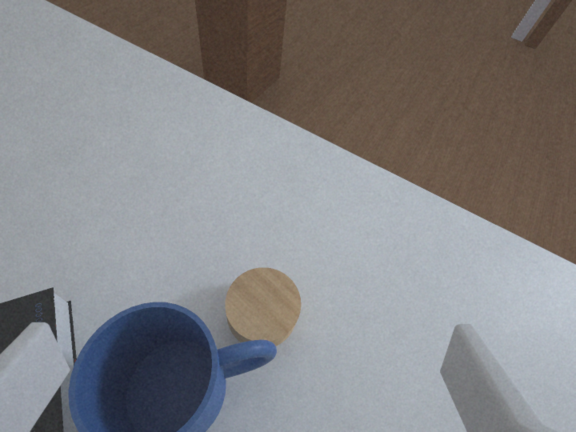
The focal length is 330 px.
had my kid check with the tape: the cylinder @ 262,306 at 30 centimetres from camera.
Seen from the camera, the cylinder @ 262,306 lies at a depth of 30 centimetres.
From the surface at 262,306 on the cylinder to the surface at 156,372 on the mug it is 10.5 centimetres.
